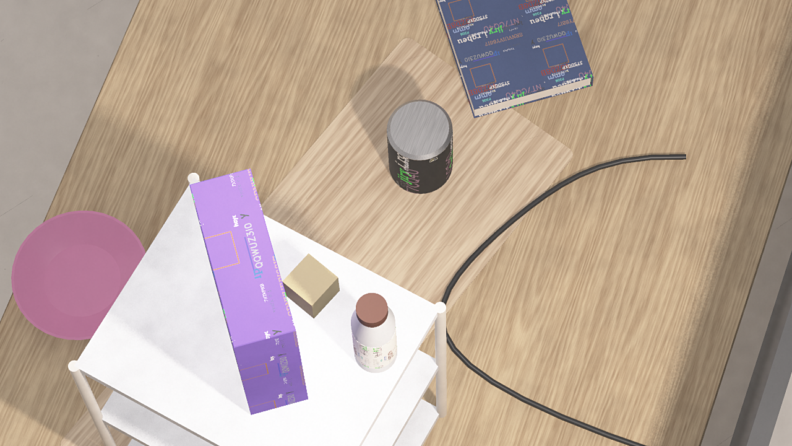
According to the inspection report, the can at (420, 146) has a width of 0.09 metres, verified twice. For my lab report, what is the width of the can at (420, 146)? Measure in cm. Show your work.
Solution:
Real size ~ 9.0 cm (from the question)
There's nothing to calculate: the width is 9.0 cm.
